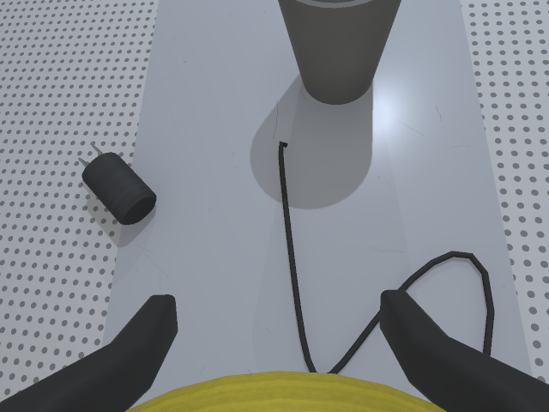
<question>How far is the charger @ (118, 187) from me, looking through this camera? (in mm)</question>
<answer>about 227mm</answer>
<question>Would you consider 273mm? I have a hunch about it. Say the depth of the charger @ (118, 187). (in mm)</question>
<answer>about 227mm</answer>
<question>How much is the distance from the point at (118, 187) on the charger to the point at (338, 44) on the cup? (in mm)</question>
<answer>about 155mm</answer>
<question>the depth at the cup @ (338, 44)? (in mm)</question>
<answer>about 188mm</answer>
